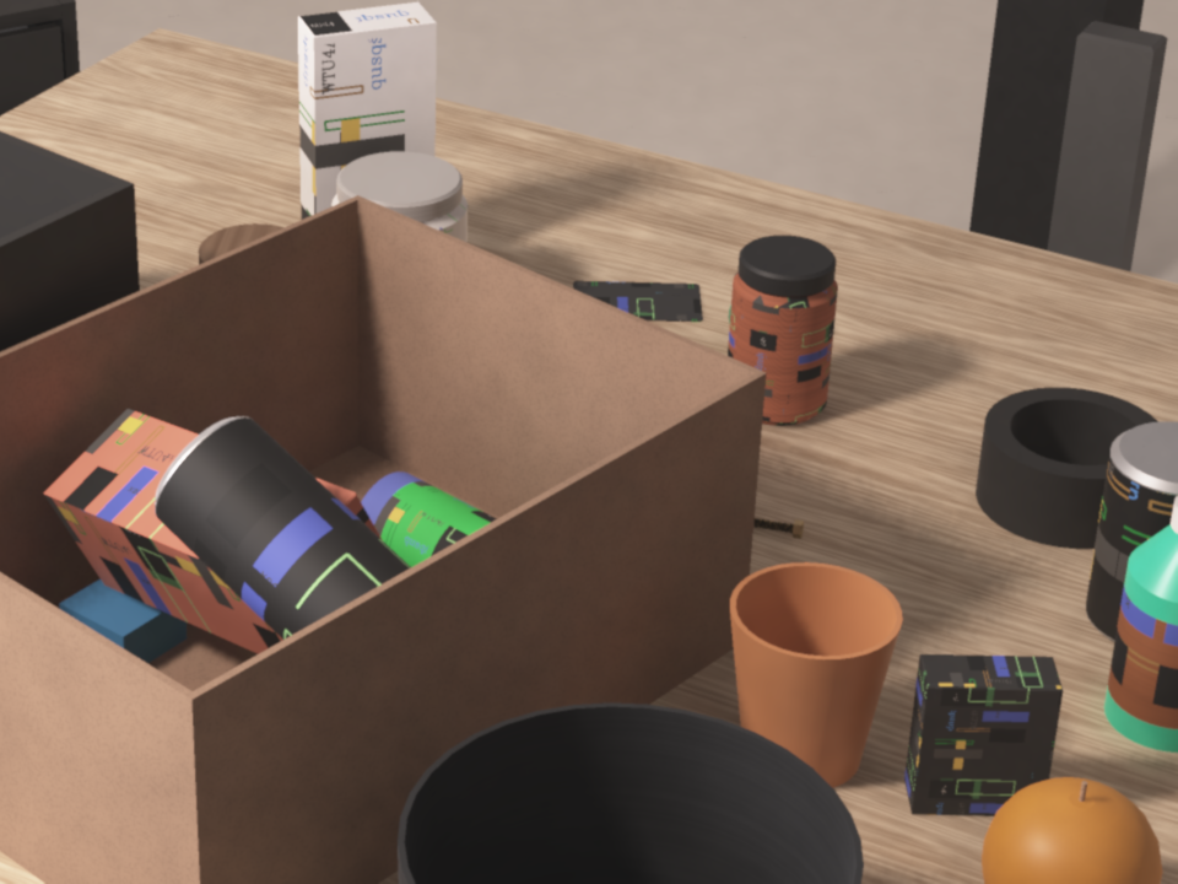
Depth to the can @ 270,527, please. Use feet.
4.2 feet
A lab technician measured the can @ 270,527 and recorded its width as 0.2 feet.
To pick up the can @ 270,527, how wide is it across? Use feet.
0.2 feet
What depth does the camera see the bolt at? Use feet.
4.9 feet
